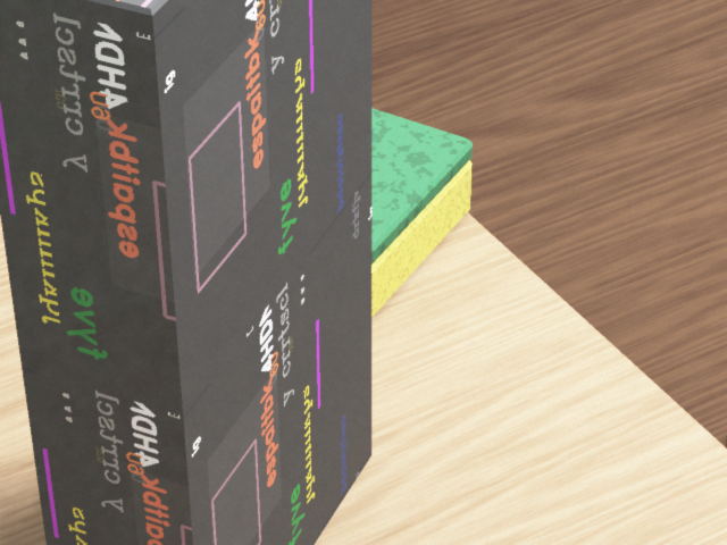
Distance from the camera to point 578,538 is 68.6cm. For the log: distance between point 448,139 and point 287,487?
About 21.3cm.

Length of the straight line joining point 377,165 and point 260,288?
About 22.4cm.

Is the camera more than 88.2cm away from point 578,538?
No.

